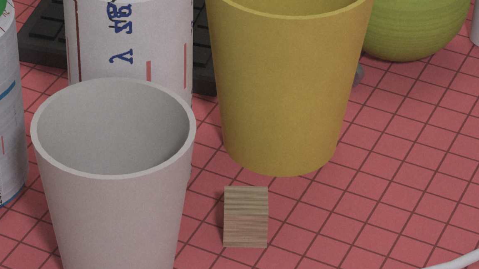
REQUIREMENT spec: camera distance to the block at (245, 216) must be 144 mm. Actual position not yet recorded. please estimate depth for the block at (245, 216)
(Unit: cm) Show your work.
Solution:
Real span ≈ 2.2 cm
Edges: (223, 216), (268, 217)
Apparent span = √((268 − 223)² + (217 − 216)²) = 45 px
Focal length ≈ 1340 px
Distance from the camera = focal length × real span ÷ apparent span = 1340 × 2.2 ÷ 45 = 65.5 cm
